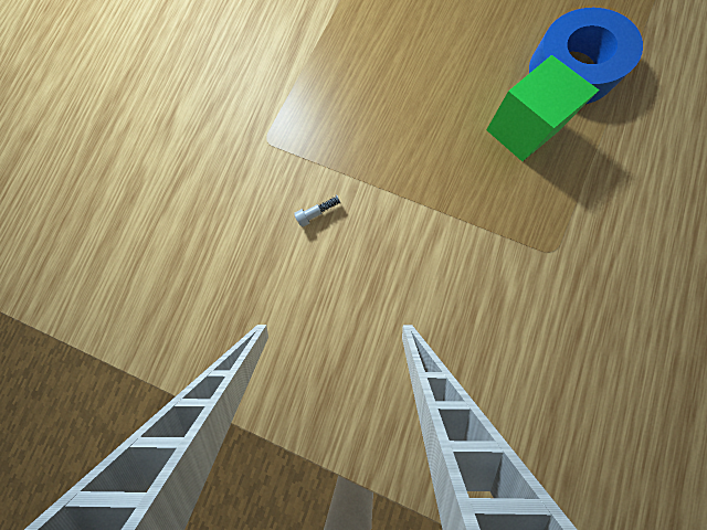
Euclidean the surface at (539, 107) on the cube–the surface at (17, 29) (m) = 0.52
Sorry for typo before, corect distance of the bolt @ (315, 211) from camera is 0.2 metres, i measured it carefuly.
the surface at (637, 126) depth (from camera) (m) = 0.19
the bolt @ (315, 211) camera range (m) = 0.2
